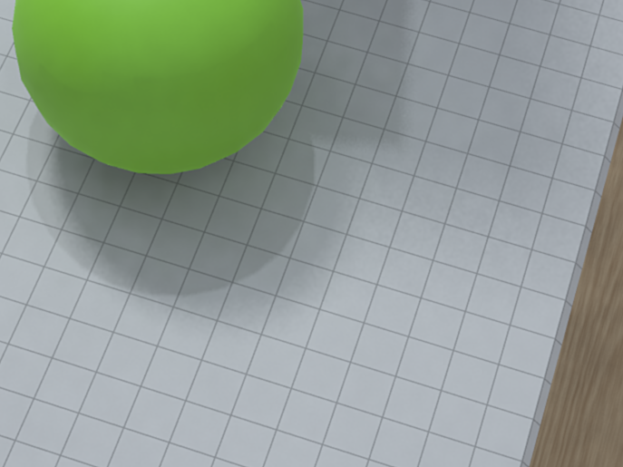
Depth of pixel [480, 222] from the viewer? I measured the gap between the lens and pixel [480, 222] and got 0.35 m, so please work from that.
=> 0.35 m
